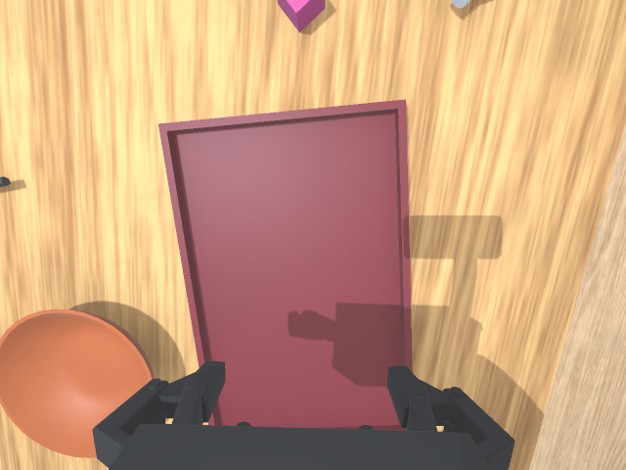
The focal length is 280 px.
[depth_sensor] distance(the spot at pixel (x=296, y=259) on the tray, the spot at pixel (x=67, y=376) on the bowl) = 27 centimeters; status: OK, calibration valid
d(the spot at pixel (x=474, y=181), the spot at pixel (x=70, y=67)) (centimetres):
36.2
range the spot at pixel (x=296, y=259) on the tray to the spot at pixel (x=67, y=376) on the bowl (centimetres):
27
